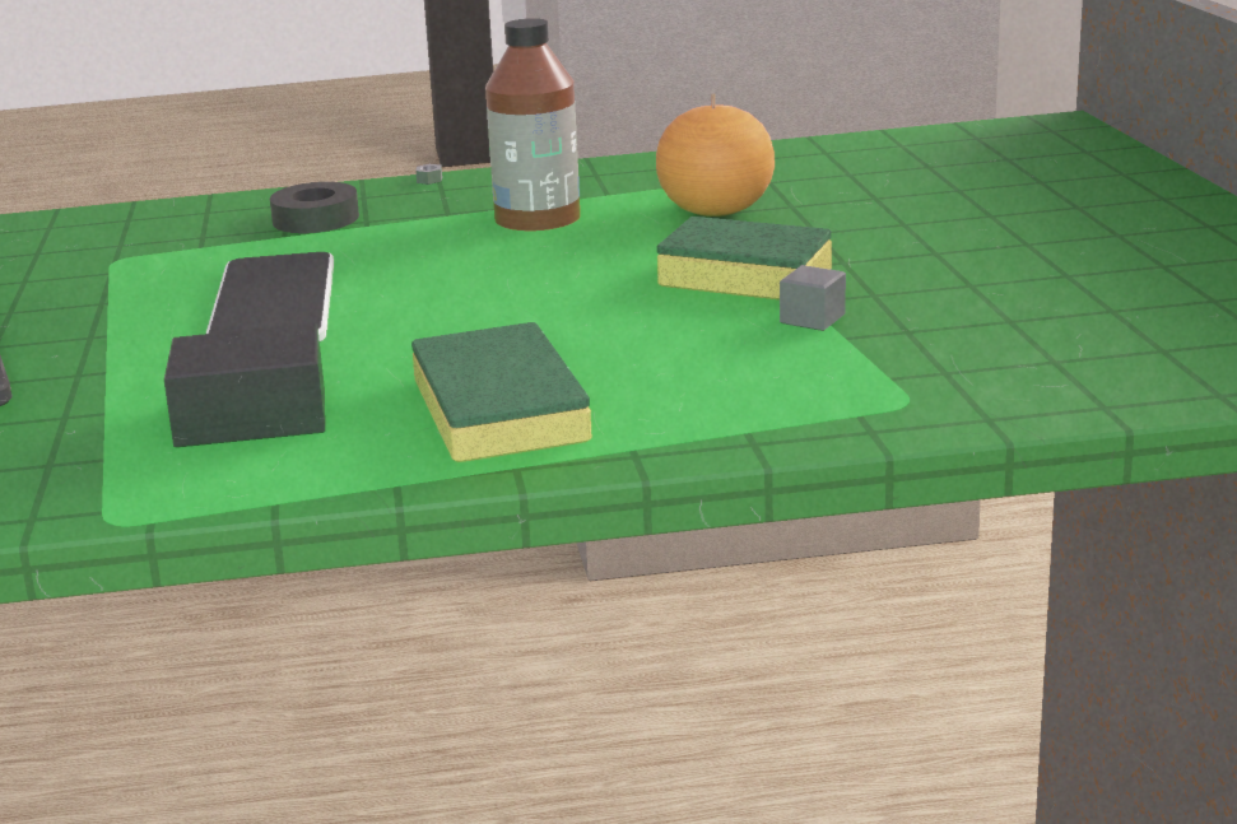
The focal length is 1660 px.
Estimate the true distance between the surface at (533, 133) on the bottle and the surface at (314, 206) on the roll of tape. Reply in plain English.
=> Straight-line distance, the surface at (533, 133) on the bottle to the surface at (314, 206) on the roll of tape: 17 cm.
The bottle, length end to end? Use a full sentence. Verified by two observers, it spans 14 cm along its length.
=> The span of the bottle along its longest direction is 14 cm.
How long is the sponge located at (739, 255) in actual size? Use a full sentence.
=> Along its longest axis, the sponge located at (739, 255) measures 10.2 cm.
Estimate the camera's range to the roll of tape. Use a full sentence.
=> The camera sees the roll of tape at a depth of 115 cm.
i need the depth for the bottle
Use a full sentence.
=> The distance between the lens and the bottle is 109.8 cm.
